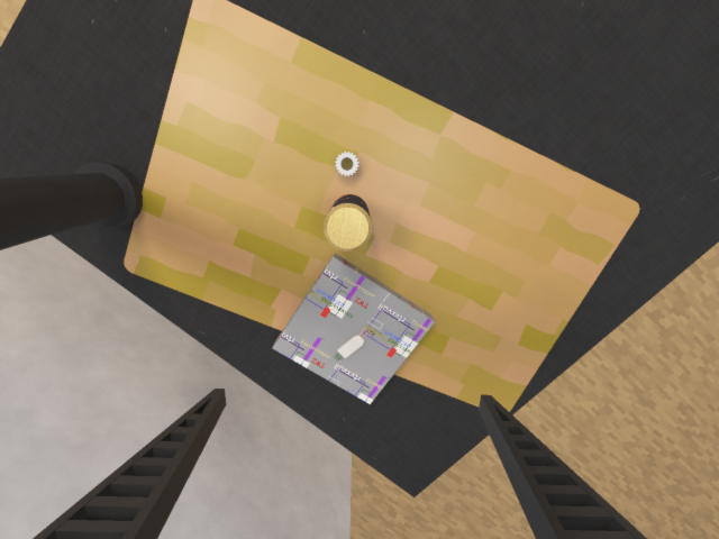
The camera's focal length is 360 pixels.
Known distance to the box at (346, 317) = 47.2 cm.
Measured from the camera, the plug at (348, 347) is 47.7 cm away.
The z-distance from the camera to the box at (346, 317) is 47.2 cm.
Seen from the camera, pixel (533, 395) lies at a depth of 53.8 cm.
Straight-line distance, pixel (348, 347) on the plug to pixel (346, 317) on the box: 4.1 cm.
